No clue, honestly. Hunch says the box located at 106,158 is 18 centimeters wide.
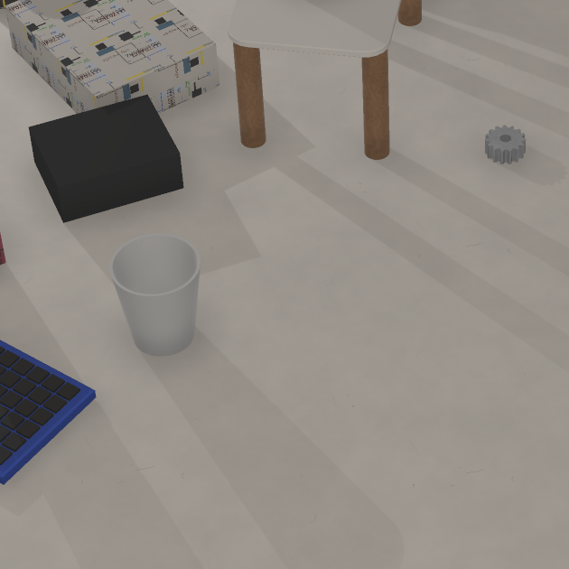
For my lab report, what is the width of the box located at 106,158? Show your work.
Distance from the camera ≈ 221.1 cm
Opposite edges: (41, 176), (171, 138)
Size in pixels = √((171 − 41)² + (176 − 138)²) = 135 px
Focal length ≈ 2130 px
True size = distance from the camera × size in pixels / focal length = 221.1 × 135 / 2130 = 14.0 cm
